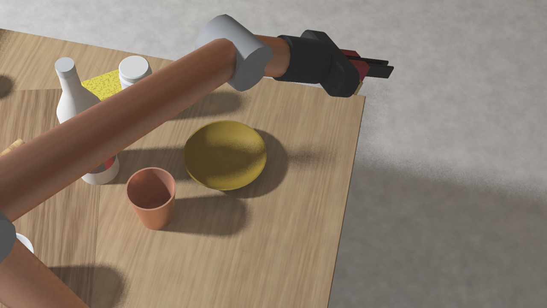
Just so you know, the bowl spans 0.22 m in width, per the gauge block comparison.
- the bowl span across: 0.22 m
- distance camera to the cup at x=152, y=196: 1.77 m
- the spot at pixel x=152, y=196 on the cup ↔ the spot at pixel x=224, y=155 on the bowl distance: 0.23 m
